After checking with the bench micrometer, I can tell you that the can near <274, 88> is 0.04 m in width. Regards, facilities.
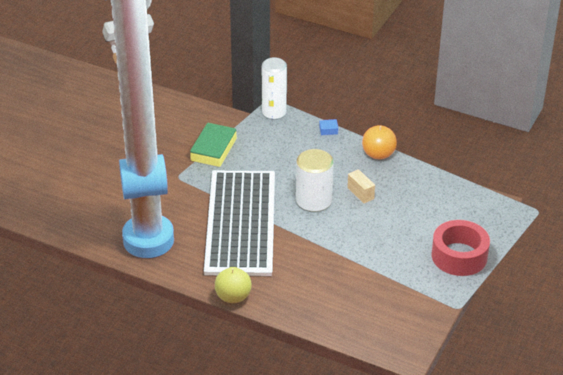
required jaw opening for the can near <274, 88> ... 0.04 m
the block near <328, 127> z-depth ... 2.25 m
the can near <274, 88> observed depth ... 2.25 m
